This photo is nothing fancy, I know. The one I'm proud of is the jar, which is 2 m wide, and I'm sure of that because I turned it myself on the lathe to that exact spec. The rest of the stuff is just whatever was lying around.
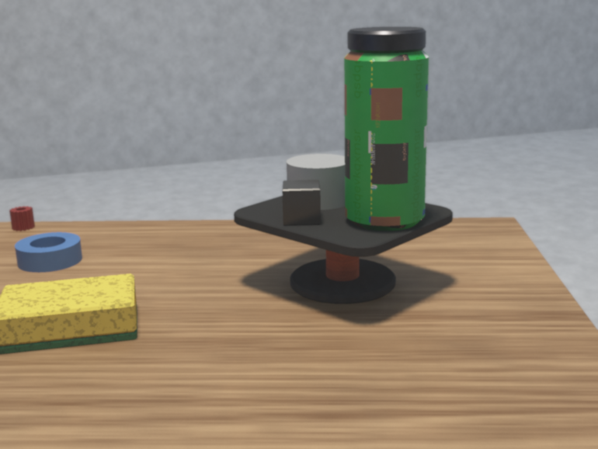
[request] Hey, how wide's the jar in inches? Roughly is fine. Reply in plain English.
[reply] I think there's been a mix-up: it looks like 2 inches, not 2 m.
